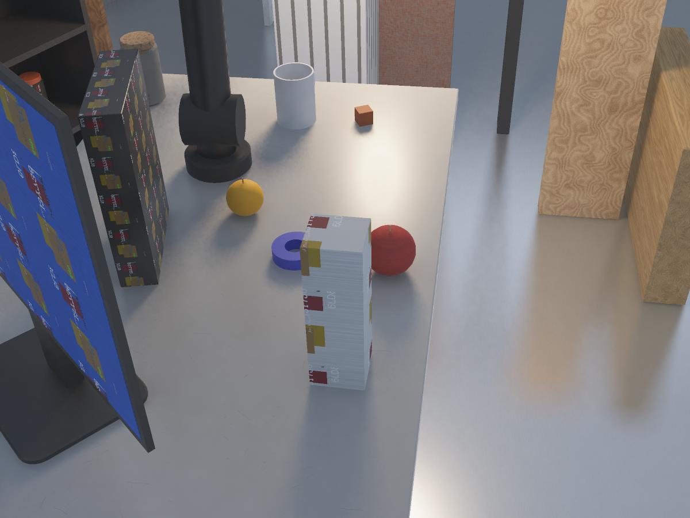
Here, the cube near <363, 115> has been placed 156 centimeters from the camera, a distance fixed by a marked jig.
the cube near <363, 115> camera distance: 156 centimeters.
